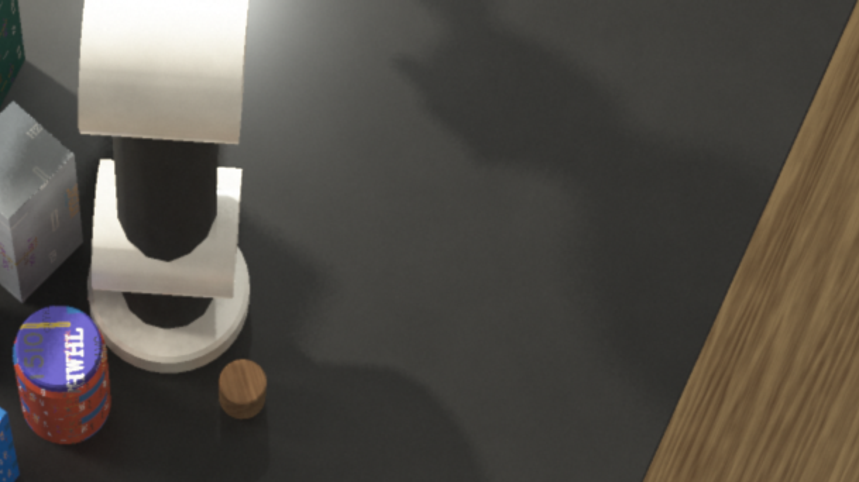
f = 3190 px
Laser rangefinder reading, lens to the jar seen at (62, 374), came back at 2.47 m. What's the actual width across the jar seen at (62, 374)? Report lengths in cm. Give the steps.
Depth ~ 247.0 cm (as stated)
Endpoints: (17, 382), (107, 367)
Size in pixels = sqrt((107 - 17)**2 + (382 - 367)**2) = 91 px
True size = depth * size in pixels / focal length = 247.0 * 91 / 3190 = 7.0 cm
